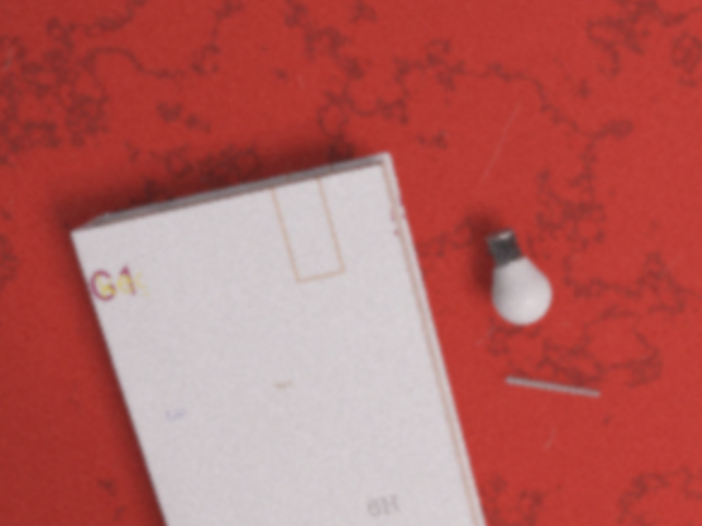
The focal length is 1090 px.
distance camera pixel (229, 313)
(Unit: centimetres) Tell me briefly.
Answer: About 41.8 centimeters from the camera.
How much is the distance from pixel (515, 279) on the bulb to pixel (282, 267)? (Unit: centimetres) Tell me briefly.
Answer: Approximately 8.7 centimeters.
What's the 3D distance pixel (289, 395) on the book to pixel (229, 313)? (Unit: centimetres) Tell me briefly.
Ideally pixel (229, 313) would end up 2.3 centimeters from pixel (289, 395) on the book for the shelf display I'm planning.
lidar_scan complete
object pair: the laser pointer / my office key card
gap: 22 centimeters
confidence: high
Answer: Looks like 3.9 centimeters.
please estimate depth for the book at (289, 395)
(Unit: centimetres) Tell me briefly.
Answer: It's 42.4 centimeters away.
